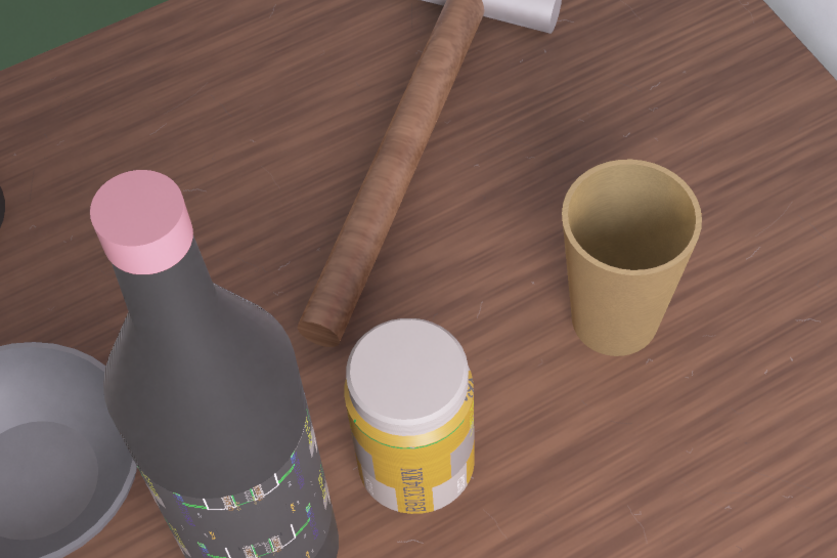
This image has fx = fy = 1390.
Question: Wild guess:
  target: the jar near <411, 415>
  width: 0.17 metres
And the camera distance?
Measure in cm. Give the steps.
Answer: Real span ~ 5.9 cm
Edges: (348, 417), (473, 415)
Span in pixels = sqrt((473 - 348)**2 + (417 - 415)**2) = 125 px
Distance = focal length * real span / span in pixels = 1390 * 5.9 / 125 = 65.6 cm
